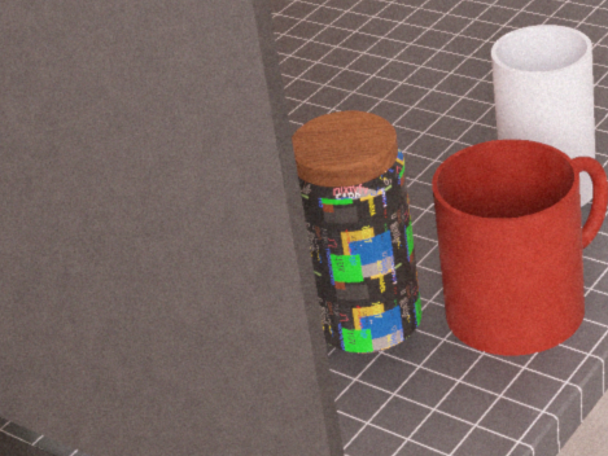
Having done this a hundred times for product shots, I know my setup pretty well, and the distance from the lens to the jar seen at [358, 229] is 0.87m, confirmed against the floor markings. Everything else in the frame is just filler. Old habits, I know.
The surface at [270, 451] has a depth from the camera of 0.58m.
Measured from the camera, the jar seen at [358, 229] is 0.87m away.
